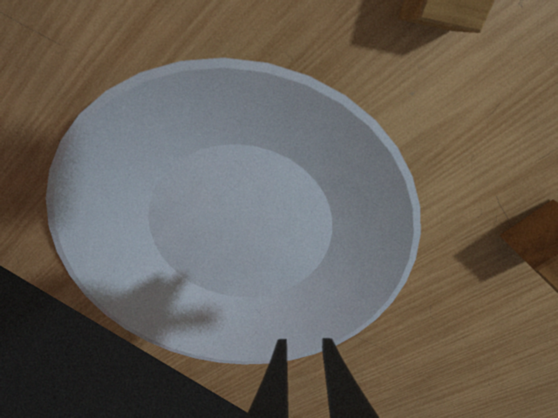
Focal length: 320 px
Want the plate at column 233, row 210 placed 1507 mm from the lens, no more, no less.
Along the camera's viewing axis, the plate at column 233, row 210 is 157 mm out.
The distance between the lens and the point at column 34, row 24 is 121 mm.
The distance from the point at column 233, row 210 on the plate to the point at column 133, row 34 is 83 mm.
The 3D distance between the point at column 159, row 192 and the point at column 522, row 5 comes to 165 mm.
